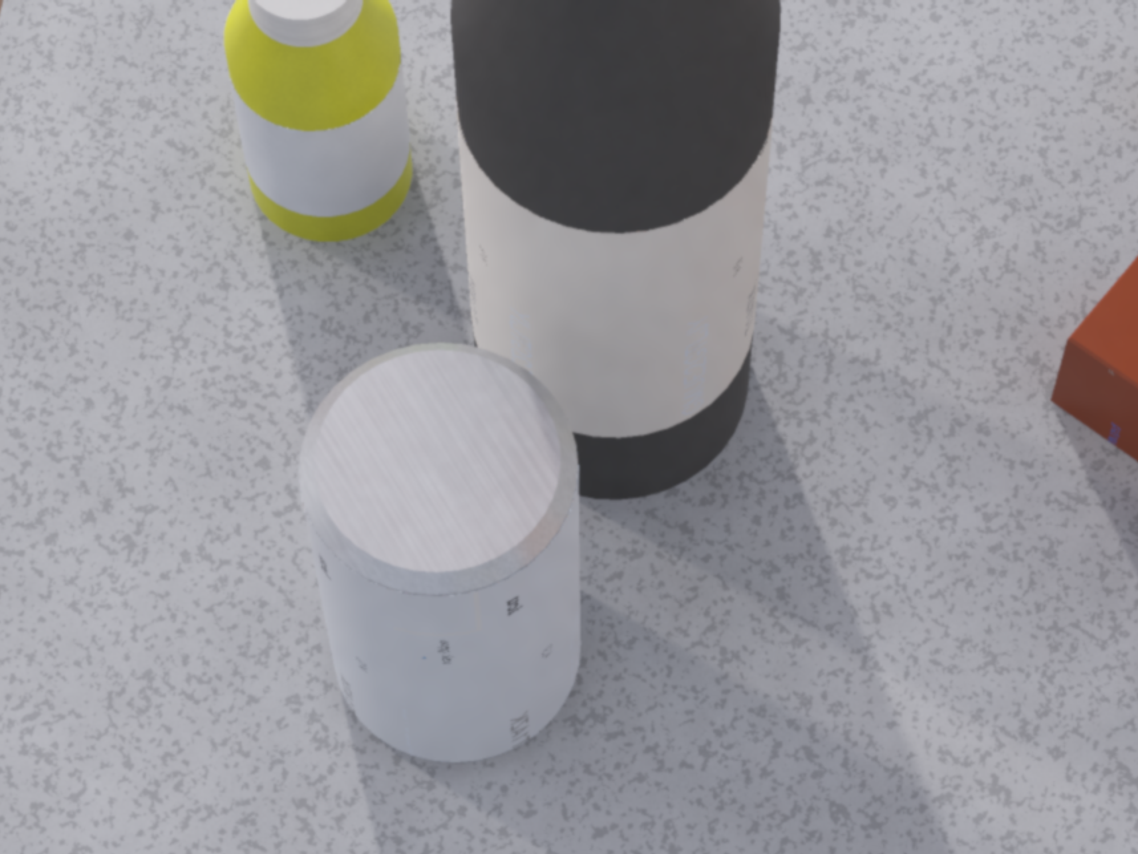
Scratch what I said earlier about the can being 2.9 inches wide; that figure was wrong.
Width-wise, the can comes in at 2.5 inches.
